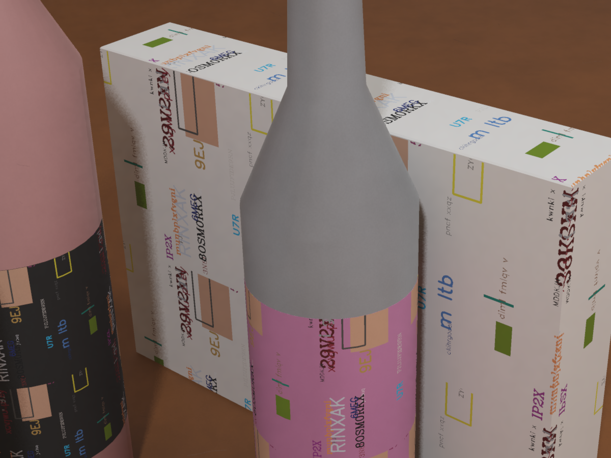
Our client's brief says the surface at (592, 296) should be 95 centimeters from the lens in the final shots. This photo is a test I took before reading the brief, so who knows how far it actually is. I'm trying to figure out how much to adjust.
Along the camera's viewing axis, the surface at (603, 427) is 64 centimeters out.
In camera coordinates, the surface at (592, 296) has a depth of 51 centimeters.
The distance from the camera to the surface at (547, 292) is 49 centimeters.
